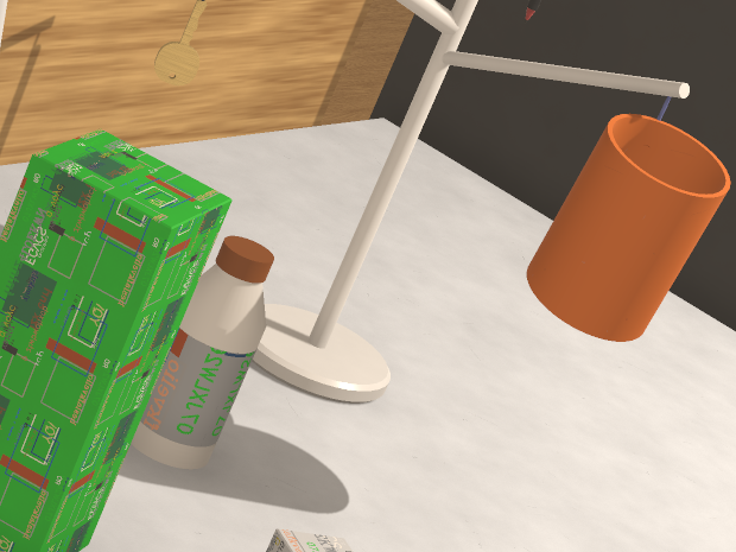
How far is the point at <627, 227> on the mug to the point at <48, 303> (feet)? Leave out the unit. 1.1
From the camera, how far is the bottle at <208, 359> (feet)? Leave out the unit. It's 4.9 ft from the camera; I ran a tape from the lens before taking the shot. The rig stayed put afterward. 4.9
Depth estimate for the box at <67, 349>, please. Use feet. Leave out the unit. 4.2
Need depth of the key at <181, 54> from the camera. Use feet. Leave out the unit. 5.4
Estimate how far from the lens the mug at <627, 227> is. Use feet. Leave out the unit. 4.8
